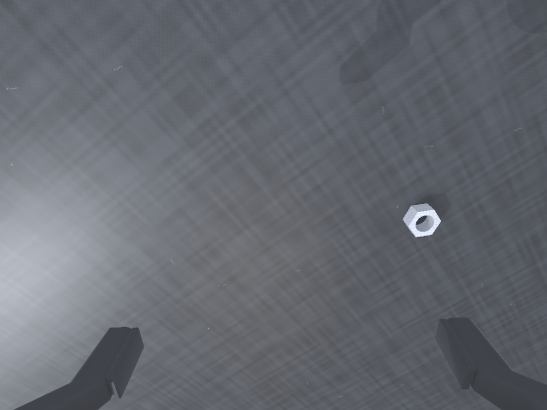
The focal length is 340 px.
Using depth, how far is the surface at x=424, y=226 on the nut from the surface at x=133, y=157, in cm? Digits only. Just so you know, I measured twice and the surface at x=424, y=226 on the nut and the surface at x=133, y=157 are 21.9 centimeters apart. 21.9
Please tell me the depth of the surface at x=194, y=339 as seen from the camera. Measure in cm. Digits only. 30.2
